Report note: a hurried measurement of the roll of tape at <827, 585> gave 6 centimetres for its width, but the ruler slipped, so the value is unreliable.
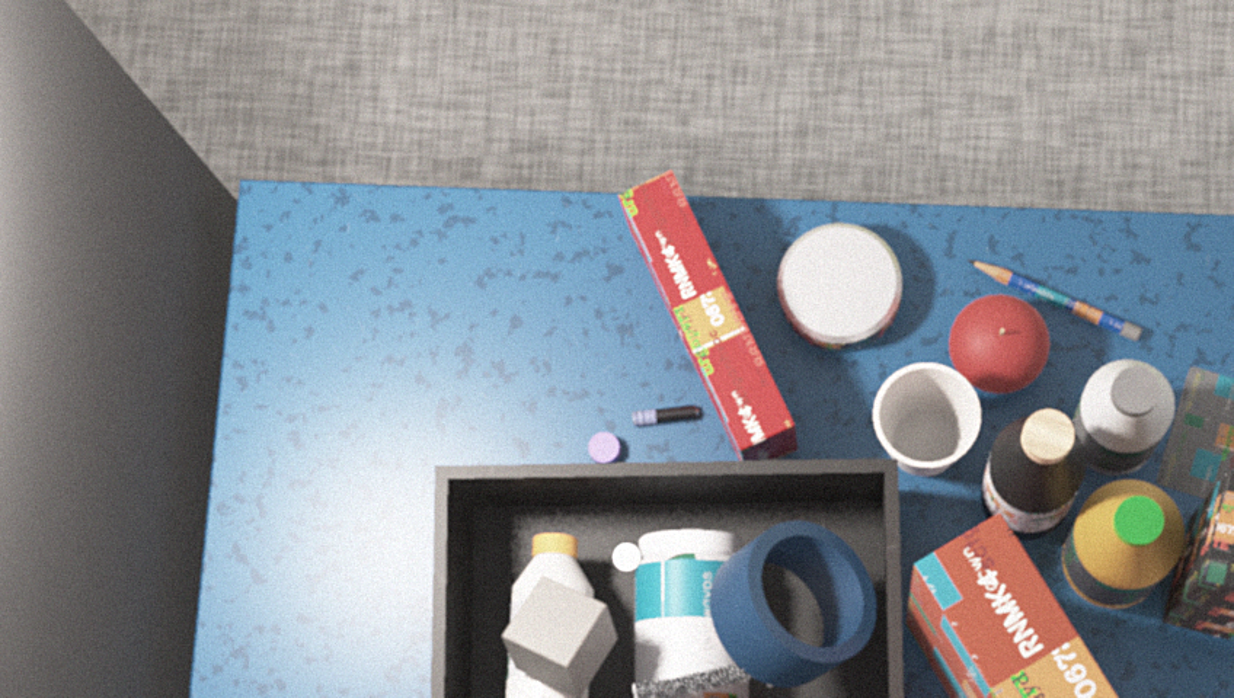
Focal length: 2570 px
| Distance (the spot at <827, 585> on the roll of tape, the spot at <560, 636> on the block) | 18 centimetres |
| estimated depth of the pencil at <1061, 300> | 177 centimetres |
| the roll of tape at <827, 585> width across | 11 centimetres |
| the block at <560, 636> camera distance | 162 centimetres |
